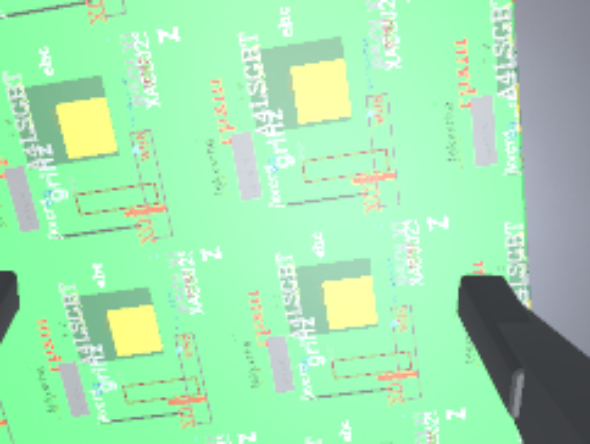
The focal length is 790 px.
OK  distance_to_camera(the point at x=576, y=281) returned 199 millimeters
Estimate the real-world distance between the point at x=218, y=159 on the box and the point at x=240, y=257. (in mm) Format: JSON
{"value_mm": 22}
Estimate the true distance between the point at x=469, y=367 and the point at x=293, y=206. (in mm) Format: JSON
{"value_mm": 53}
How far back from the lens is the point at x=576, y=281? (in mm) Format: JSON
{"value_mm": 199}
